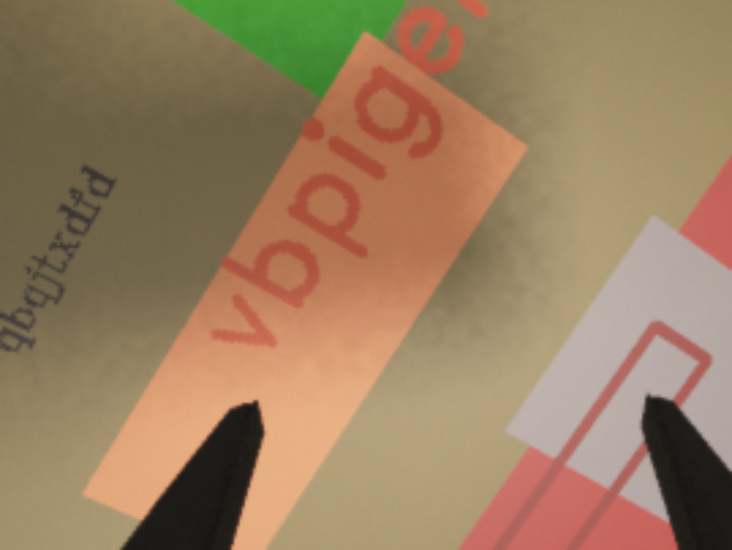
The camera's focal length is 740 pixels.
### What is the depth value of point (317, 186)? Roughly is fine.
Looks like 18 centimetres.

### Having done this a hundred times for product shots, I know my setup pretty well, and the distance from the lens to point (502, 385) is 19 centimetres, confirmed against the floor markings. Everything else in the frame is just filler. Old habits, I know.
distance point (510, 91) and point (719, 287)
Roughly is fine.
I get 8 centimetres.

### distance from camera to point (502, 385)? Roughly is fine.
It's 19 centimetres.

